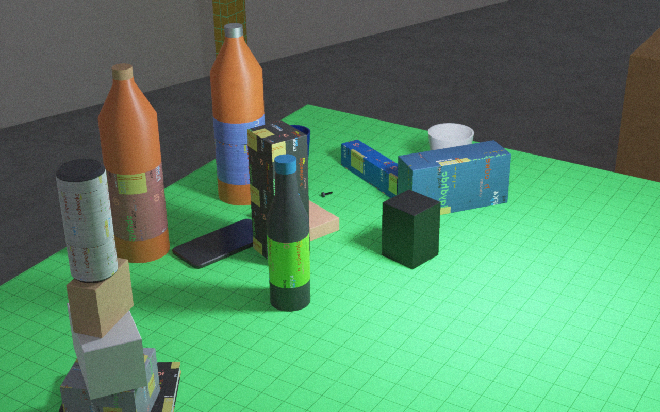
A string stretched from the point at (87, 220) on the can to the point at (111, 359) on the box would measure 0.17 m.
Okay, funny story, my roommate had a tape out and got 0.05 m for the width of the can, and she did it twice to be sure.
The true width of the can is 0.05 m.
